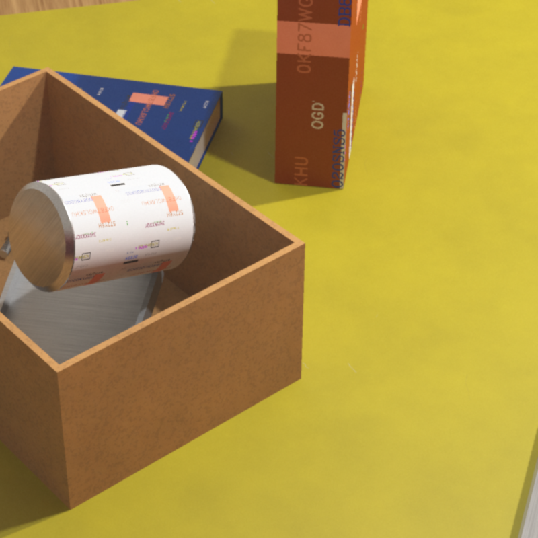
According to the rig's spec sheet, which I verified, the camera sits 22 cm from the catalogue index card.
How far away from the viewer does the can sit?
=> 103.5 cm
